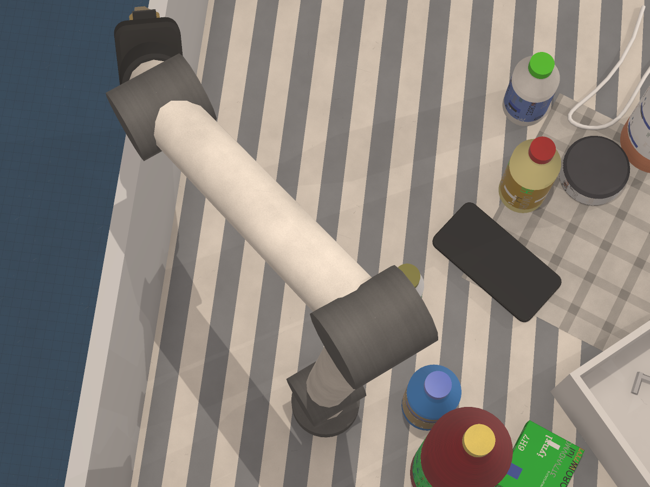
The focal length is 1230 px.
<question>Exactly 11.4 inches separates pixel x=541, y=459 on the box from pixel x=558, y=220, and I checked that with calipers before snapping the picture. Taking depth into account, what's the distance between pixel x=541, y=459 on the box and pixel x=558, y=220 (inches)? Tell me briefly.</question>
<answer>Straight line: 11.4 inches.</answer>
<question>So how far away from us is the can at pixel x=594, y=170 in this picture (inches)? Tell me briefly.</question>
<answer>56.9 inches.</answer>
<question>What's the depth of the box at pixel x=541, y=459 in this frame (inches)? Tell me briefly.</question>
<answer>The camera is 53.4 inches from the box at pixel x=541, y=459.</answer>
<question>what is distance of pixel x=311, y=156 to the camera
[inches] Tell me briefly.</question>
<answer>It's 58.4 inches away.</answer>
